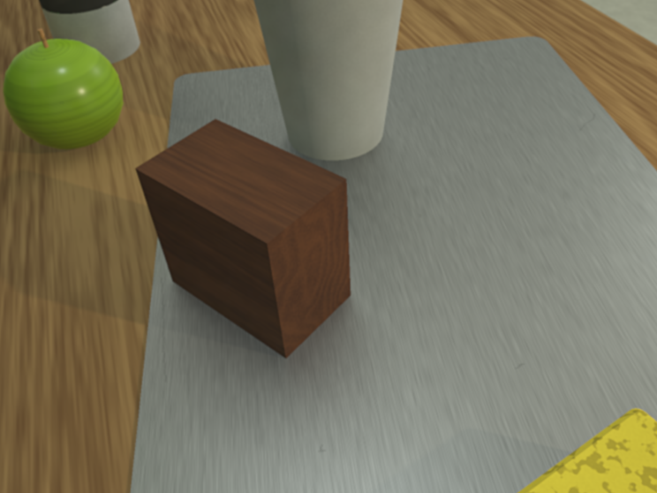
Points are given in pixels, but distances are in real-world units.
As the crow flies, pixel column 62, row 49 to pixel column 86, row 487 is 24 centimeters.
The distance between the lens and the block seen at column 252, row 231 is 21 centimeters.
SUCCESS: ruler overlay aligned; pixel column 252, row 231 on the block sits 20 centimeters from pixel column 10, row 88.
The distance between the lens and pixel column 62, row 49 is 33 centimeters.
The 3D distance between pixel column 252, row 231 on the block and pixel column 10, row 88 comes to 20 centimeters.
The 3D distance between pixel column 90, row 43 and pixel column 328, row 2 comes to 22 centimeters.
